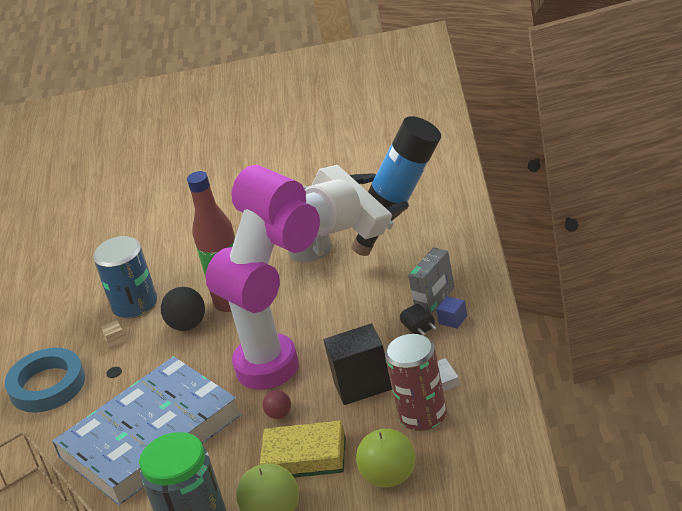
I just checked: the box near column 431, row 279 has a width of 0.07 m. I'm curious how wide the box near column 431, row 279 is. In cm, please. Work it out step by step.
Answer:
Physical span = 7.0 cm (from the question)
Answer: 7.0 cm
